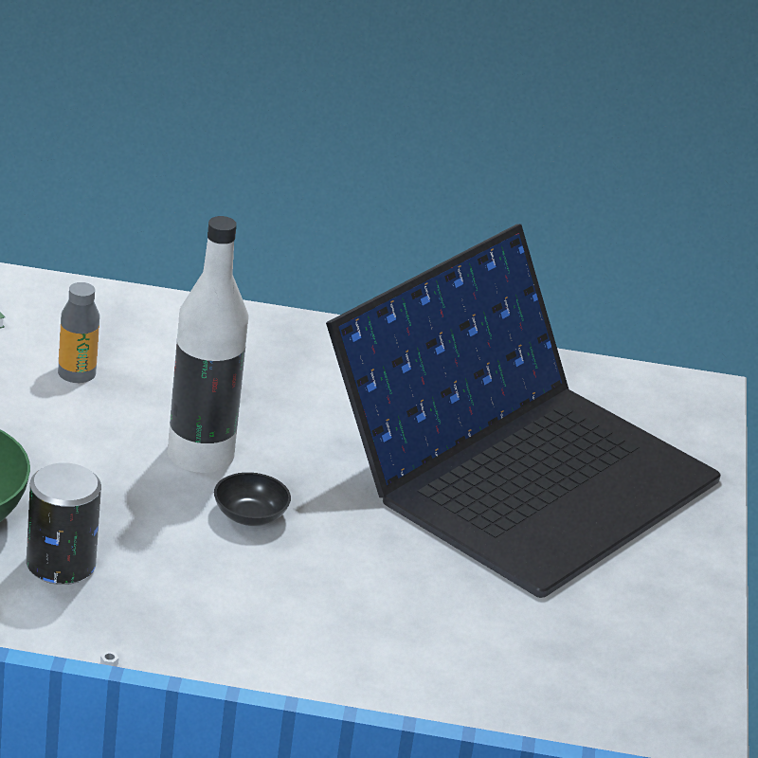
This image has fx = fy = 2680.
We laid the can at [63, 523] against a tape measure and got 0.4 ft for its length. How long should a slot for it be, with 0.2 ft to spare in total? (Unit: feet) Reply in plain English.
It works out to 0.6 ft.
